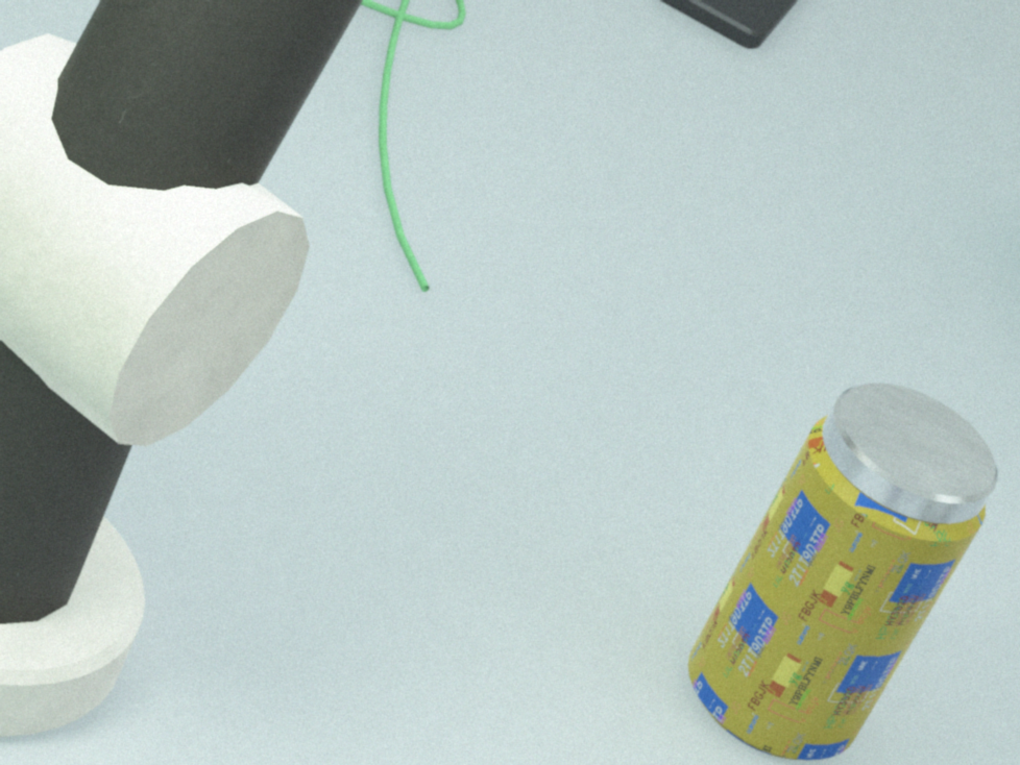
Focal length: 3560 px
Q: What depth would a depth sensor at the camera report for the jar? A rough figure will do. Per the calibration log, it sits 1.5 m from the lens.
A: The jar has a depth from the camera of 1.5 m.
